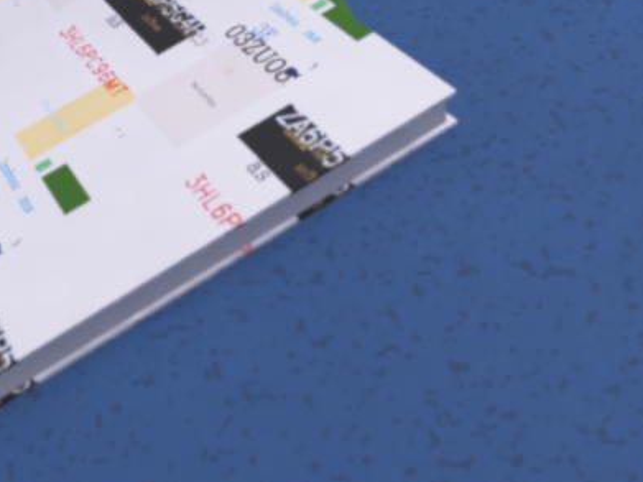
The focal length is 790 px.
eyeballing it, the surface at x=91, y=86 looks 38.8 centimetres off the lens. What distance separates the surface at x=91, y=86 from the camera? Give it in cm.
Somewhere near 22.1 centimetres.
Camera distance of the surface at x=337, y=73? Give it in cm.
Roughly 20.4 centimetres from the viewpoint.
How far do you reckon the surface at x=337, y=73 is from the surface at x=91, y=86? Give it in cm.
Around 7.1 centimetres.
